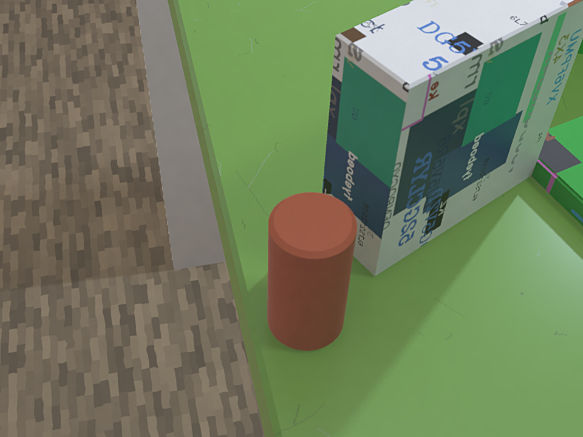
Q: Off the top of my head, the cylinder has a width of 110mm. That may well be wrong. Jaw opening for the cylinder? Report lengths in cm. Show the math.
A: Distance ≈ 21.3 cm
Edge pixels: (268, 271), (350, 272)
Size in pixels = √((350 - 268)² + (272 - 271)²) = 82 px
Focal length ≈ 760 px
Actual size = distance · size in pixels / focal length = 21.3 · 82 / 760 = 2.3 cm
